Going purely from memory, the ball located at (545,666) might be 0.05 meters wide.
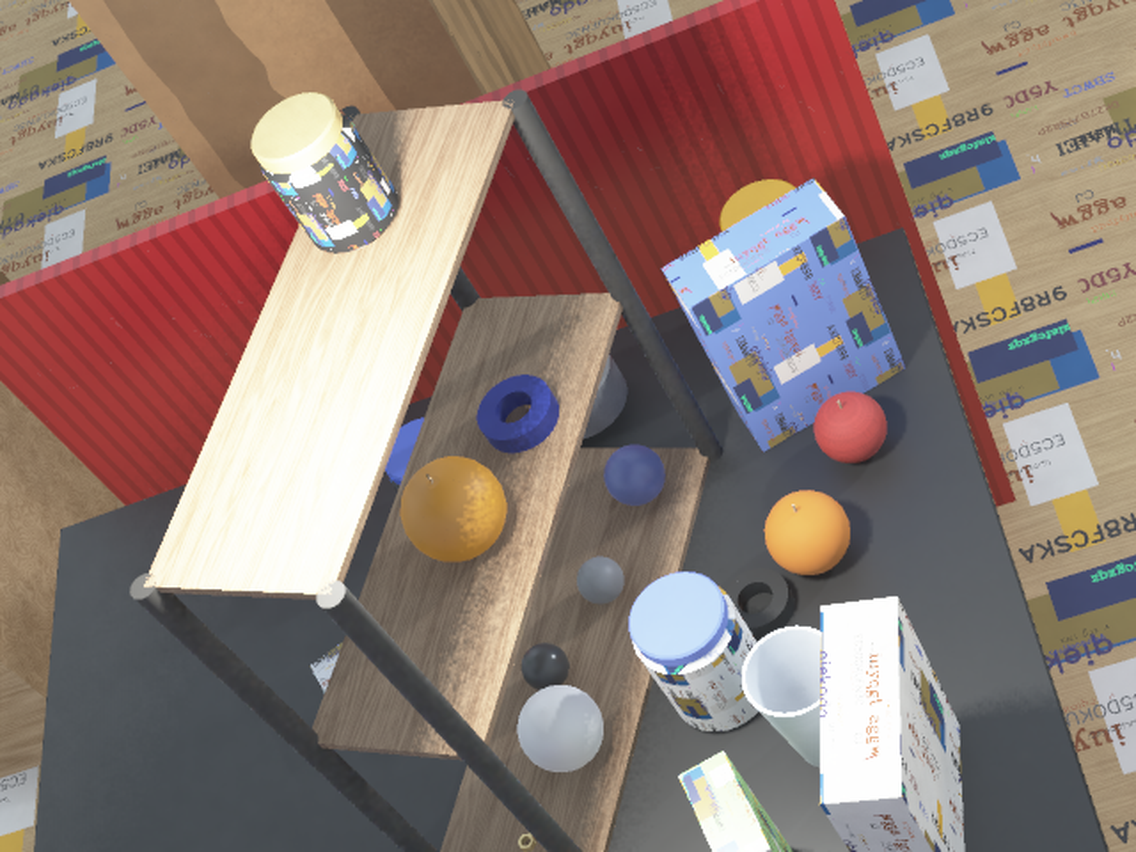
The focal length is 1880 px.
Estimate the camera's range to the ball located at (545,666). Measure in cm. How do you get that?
Real size ≈ 4.0 cm
Opposite edges: (522, 671), (566, 659)
Apparent size = √((566 - 522)² + (671 - 659)²) = 46 px
Distance = focal length × real size / apparent size = 1880 × 4.0 / 46 = 163.5 cm
